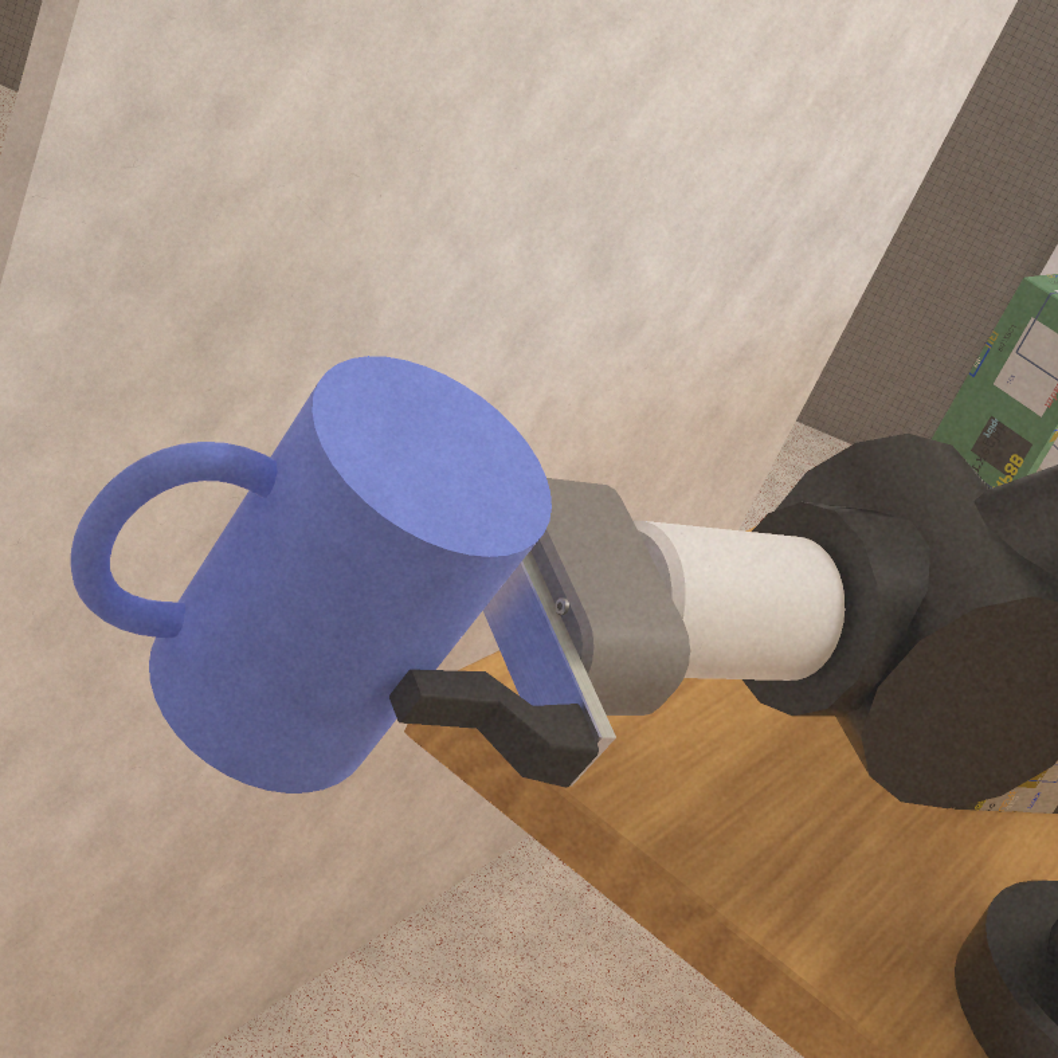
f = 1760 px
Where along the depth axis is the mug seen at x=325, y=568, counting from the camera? 43.9 cm
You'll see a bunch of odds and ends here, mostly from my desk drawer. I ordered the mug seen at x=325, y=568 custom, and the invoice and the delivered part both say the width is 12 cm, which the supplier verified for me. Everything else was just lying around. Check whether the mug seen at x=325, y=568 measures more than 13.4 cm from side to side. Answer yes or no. No
